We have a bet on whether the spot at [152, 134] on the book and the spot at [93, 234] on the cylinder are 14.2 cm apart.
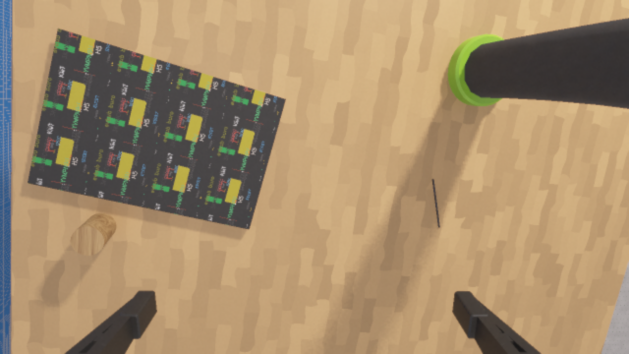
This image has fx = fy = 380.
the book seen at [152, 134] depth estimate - 42.6 cm.
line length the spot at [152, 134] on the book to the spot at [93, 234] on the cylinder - 12.1 cm.
